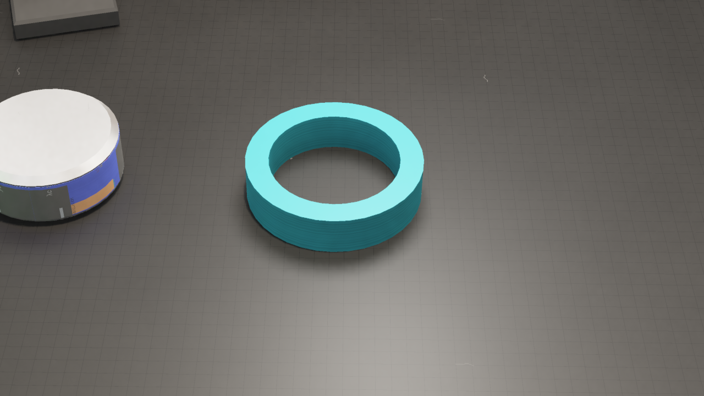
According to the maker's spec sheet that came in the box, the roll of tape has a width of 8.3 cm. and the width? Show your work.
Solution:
Actual span ≈ 8.3 cm (given)
So the width is 8.3 cm.
